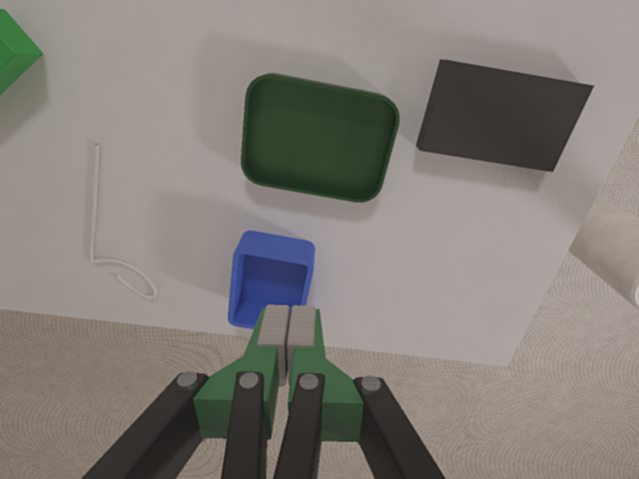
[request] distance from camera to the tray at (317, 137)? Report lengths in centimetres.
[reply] approximately 36.3 centimetres
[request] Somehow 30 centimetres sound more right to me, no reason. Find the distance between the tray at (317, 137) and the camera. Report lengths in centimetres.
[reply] approximately 36.3 centimetres
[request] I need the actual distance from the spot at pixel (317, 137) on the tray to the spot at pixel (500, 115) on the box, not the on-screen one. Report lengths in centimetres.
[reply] approximately 17.5 centimetres
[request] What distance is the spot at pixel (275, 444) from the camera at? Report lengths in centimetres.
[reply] approximately 203 centimetres
